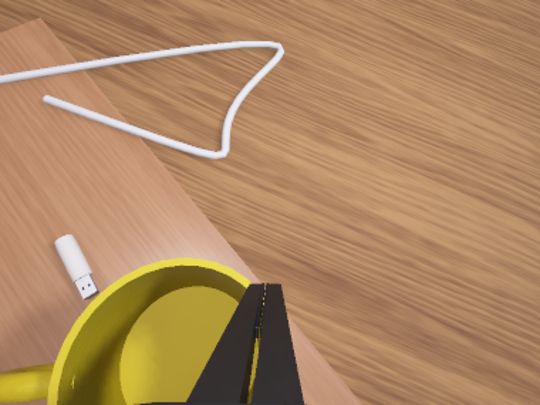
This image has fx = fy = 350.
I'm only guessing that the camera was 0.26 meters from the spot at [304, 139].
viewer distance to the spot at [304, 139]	0.28 meters
